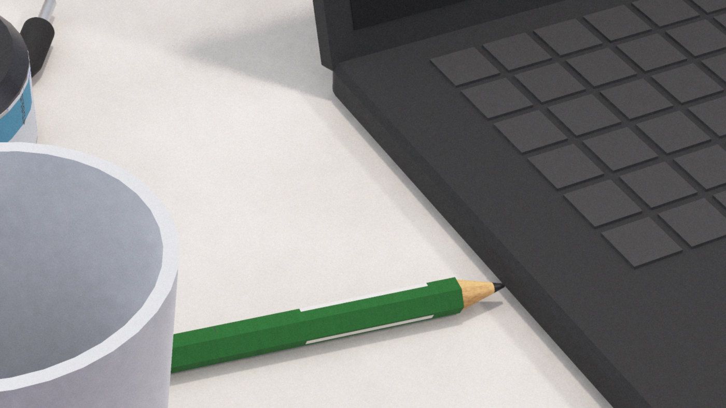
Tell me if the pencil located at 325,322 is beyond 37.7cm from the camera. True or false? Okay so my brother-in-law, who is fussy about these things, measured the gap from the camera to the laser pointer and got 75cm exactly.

True.

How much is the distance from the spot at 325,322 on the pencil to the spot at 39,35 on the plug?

Approximately 16.1cm.

